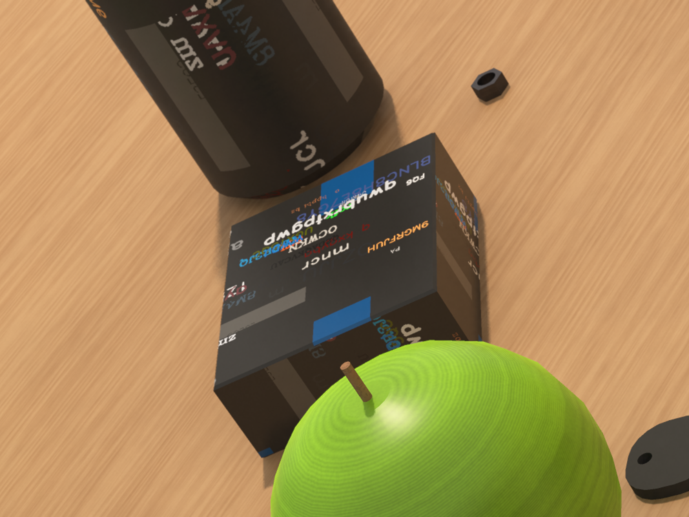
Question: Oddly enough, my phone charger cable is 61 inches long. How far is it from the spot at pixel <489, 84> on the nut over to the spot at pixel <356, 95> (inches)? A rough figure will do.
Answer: 2 inches

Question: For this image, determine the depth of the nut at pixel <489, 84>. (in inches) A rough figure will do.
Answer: 33 inches

